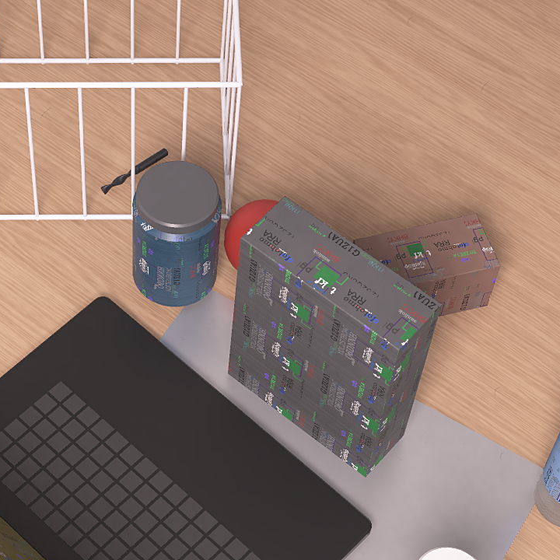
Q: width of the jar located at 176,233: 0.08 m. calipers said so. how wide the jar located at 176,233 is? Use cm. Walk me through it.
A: Actual size = 8.0 cm, as given
There's nothing to calculate: the width is 8.0 cm.
